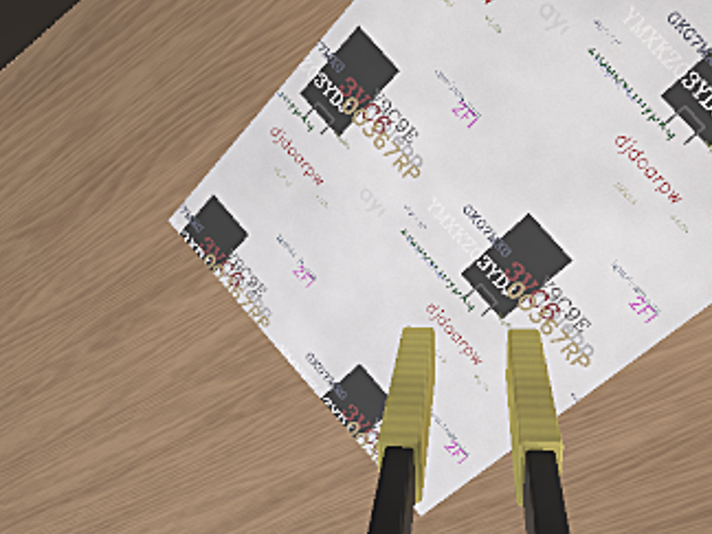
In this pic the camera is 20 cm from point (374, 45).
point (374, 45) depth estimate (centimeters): 20
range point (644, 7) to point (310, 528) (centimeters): 25
